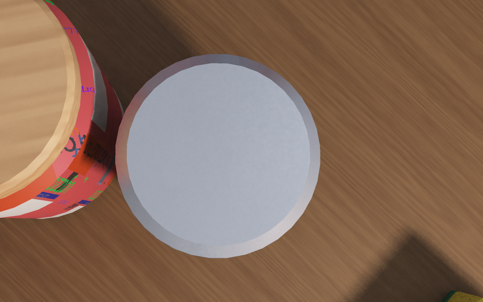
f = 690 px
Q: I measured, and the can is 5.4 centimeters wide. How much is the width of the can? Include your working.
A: Actual size = 5.4 cm (given)
Answer: 5.4 cm
